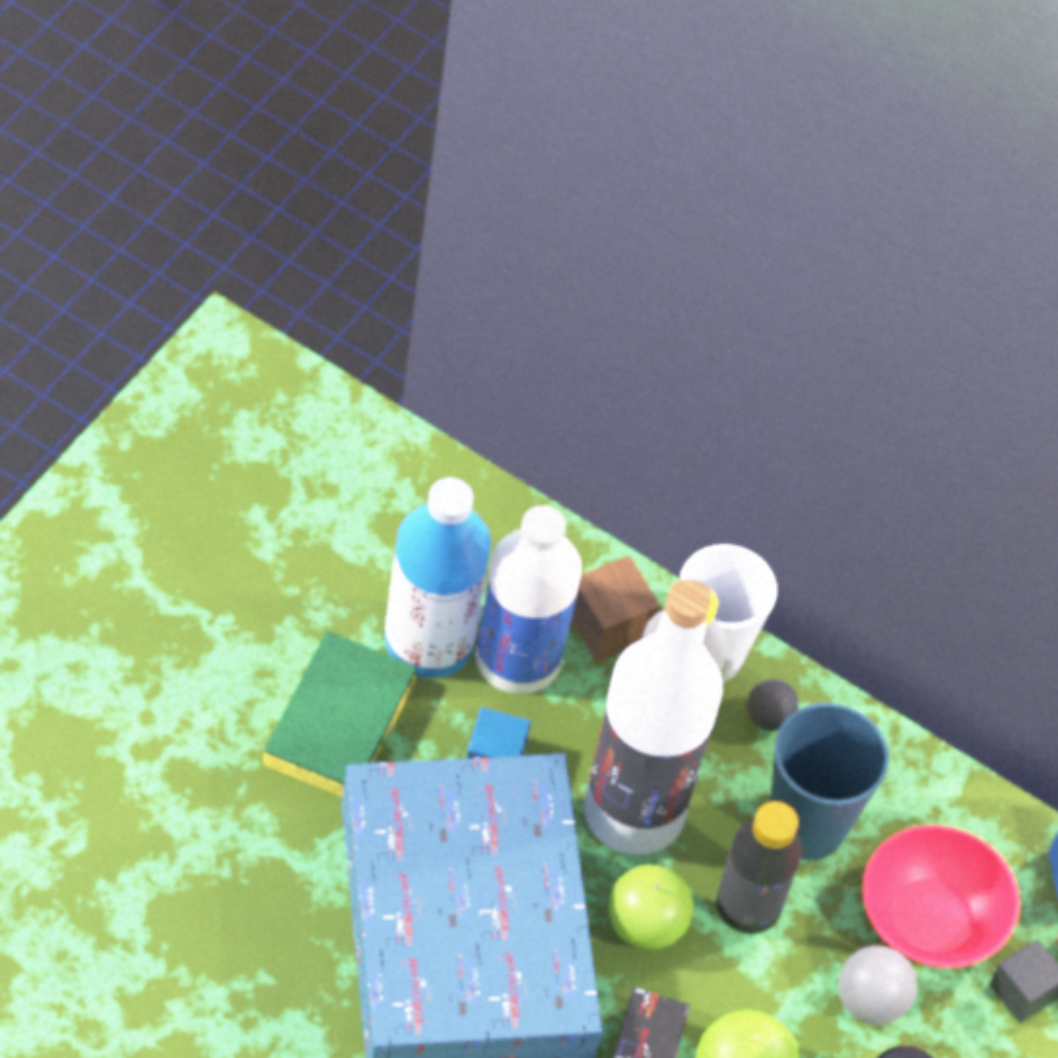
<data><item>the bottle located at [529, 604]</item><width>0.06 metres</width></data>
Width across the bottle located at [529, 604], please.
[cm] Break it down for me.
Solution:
True size ≈ 6.0 cm (from the question)
There's nothing to calculate: the width is 6.0 cm.
